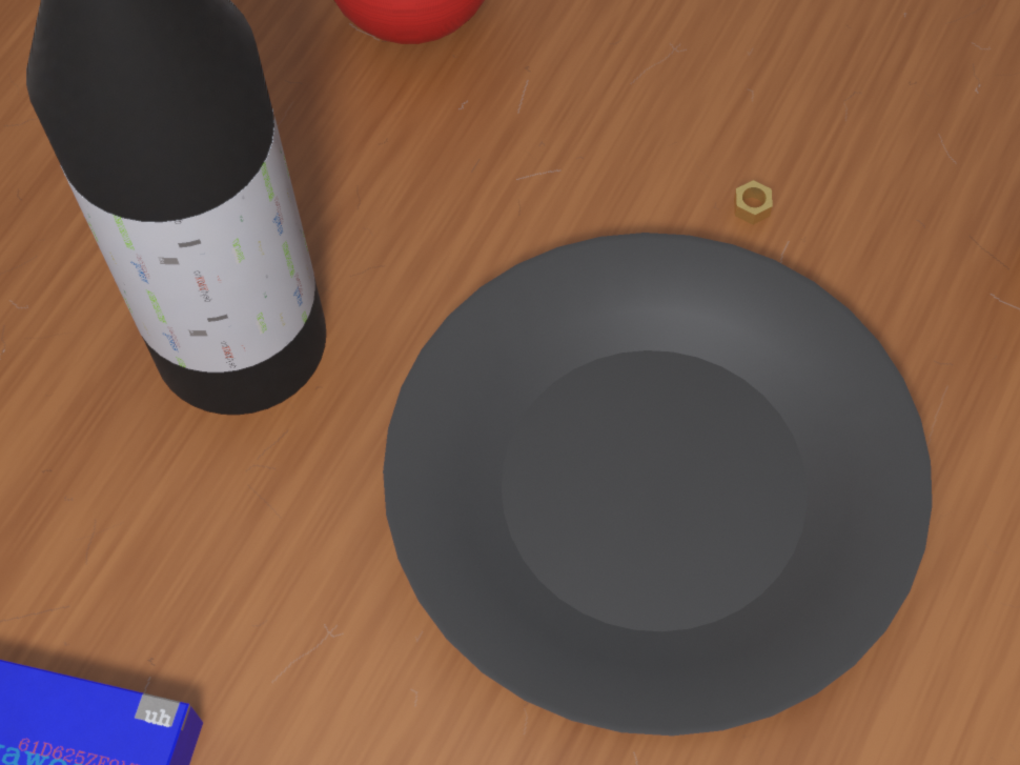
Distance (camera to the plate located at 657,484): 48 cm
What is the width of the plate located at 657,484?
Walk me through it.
Distance from the camera = 48.0 cm, as given
Edge pixels: (386, 505), (929, 463)
Apparent size = sqrt((929 - 386)^2 + (505 - 463)^2) = 545 px
Focal length: about 1570 px
Actual size = distance from the camera * apparent size / focal length = 48.0 * 545 / 1570 = 16.7 cm
